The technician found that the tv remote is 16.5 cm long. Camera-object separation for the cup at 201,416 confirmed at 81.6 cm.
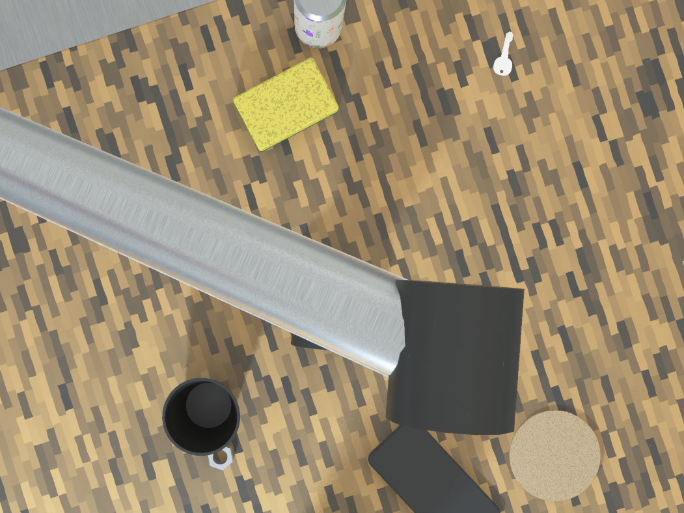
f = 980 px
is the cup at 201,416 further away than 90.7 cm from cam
nope

